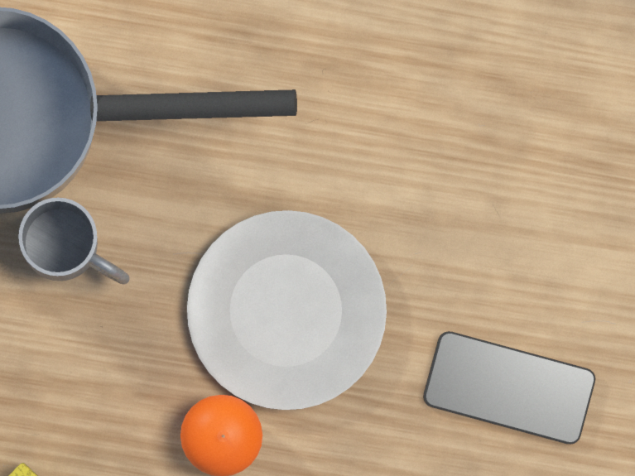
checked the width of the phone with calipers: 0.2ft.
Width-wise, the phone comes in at 0.2ft.
